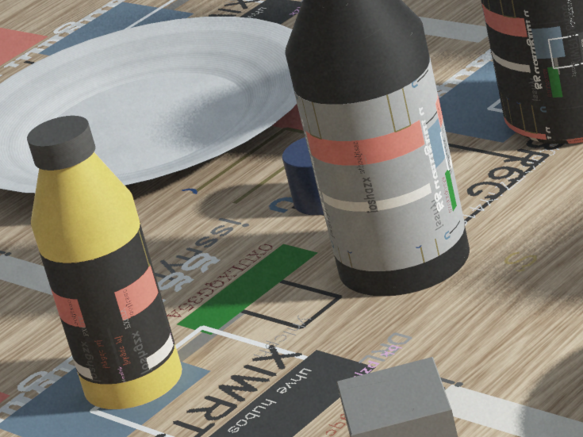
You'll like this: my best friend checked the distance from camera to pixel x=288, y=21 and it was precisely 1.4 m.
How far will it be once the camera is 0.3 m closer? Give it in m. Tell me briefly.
It works out to 1.1 m.
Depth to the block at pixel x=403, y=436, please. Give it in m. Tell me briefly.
0.902 m.
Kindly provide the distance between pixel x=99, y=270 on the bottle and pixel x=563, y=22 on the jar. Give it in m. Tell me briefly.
0.291 m
